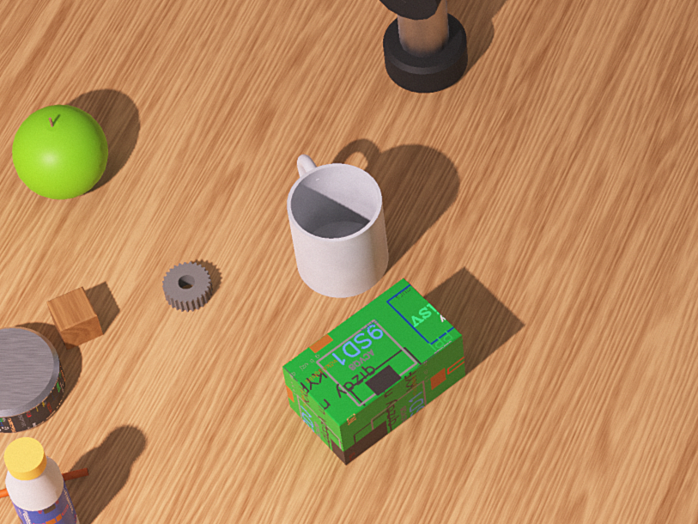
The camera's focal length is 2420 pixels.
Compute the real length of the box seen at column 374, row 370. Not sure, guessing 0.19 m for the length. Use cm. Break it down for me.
Depth ~ 191.4 cm
Endpoints: (305, 422), (444, 318)
Size in pixels = sqrt((444 - 305)**2 + (422 - 318)**2) = 174 px
Actual size = depth * size in pixels / focal length = 191.4 * 174 / 2420 = 13.8 cm
